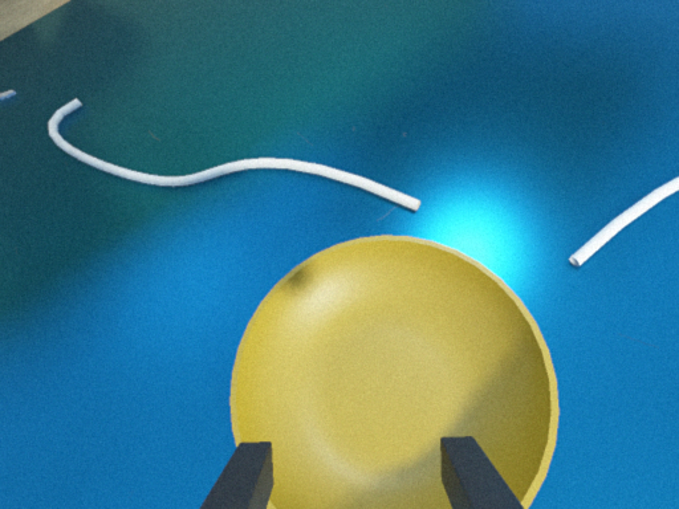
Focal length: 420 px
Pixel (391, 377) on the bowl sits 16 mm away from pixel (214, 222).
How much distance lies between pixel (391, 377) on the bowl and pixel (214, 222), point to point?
Roughly 16.5 cm. The 16 mm figure must have the wrong number or unit.
